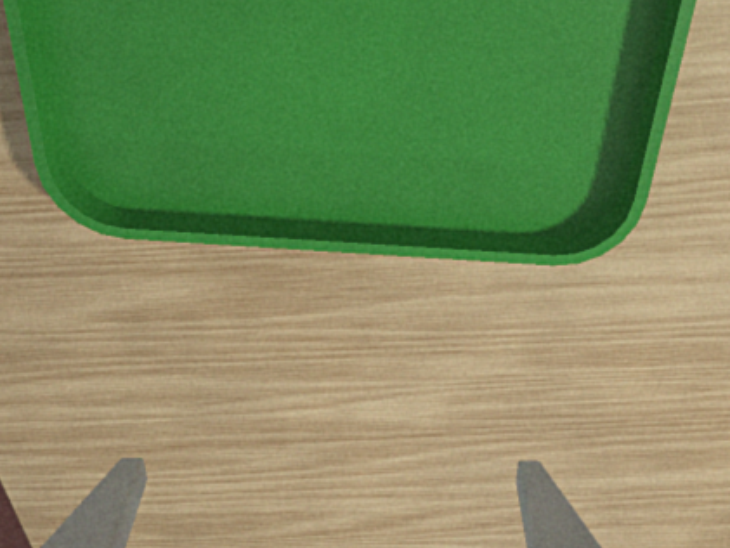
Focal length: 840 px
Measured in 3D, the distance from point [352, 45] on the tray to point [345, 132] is 3.7 cm.
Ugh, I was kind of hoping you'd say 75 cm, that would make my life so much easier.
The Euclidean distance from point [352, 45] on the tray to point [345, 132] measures 3.7 cm.
